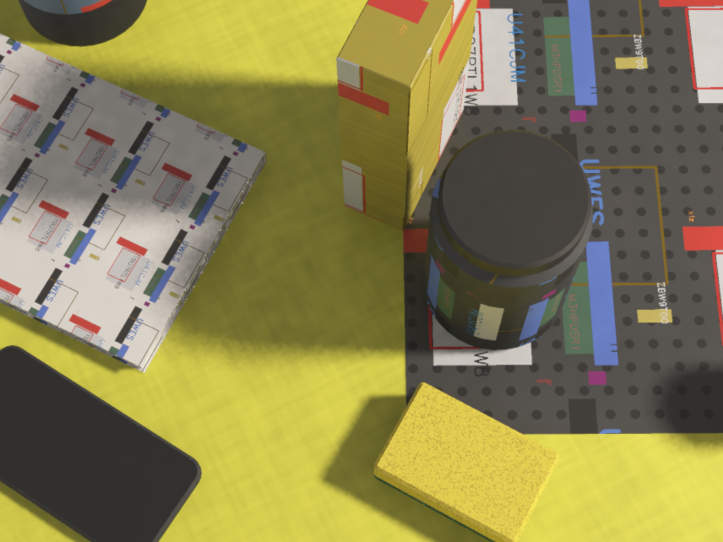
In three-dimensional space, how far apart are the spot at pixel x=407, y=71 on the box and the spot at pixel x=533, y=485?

9.7 inches

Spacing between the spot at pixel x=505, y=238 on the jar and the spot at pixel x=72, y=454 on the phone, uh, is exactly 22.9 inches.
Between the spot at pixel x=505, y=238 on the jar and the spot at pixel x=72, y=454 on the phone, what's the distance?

22.9 inches

